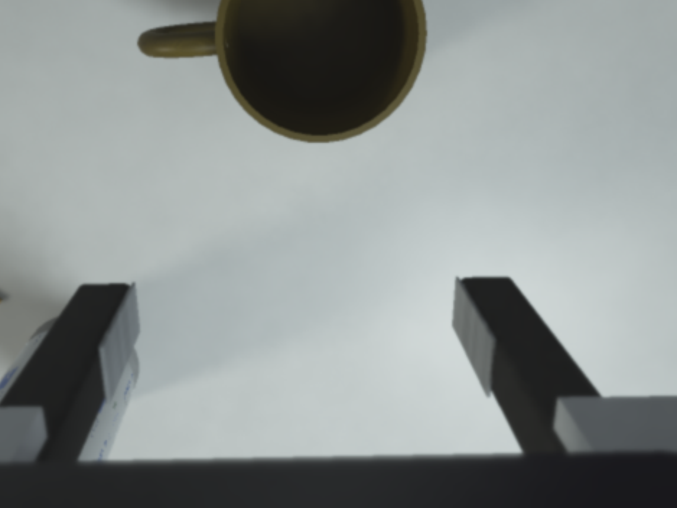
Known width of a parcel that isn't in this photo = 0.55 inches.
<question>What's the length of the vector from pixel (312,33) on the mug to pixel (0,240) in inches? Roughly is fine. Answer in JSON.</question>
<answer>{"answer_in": 8}</answer>
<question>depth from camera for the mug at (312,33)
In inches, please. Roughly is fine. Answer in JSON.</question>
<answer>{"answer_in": 12}</answer>
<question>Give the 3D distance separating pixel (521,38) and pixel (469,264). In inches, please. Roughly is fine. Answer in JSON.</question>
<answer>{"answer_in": 5}</answer>
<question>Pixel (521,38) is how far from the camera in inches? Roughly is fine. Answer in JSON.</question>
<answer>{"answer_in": 13}</answer>
